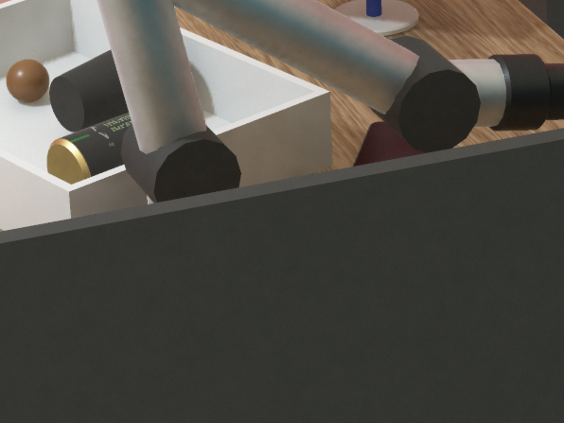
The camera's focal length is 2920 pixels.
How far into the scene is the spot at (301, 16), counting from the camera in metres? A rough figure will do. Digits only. 2.4
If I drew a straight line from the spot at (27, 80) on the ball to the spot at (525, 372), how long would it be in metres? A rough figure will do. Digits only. 0.7
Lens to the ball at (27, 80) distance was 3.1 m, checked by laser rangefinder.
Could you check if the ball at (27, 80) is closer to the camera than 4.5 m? yep
